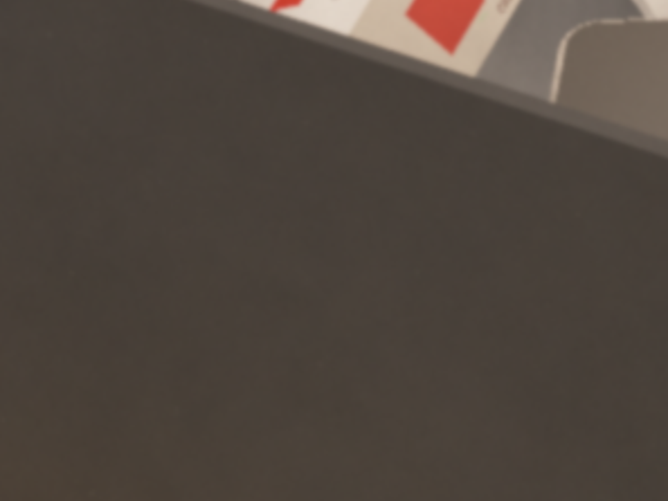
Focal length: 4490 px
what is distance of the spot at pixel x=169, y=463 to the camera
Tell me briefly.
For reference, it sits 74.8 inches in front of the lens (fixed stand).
In camera coordinates, the spot at pixel x=169, y=463 has a depth of 74.8 inches.
